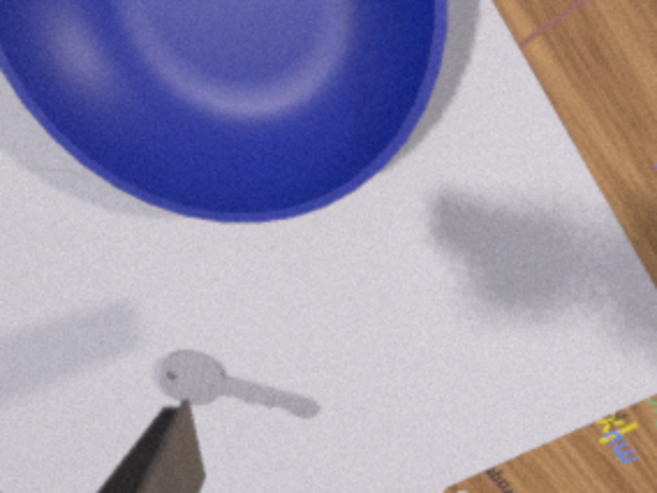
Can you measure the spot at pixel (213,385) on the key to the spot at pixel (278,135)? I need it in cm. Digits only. 9.7
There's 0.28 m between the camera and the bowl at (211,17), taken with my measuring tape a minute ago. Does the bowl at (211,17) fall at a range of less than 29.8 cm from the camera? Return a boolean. true
